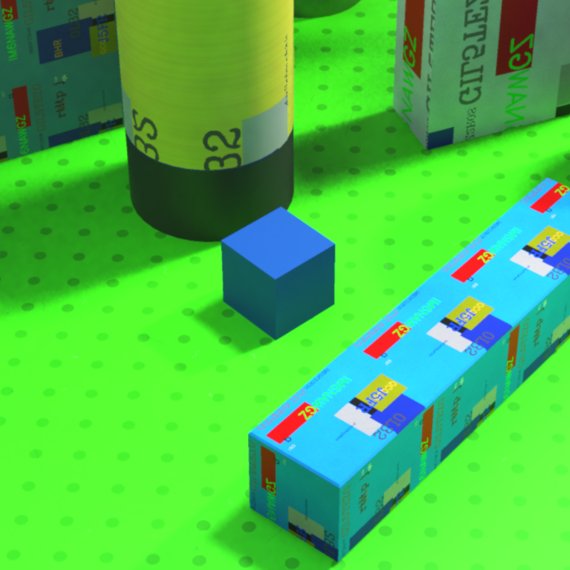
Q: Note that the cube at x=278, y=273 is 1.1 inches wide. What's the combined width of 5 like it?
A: 5.5 inches
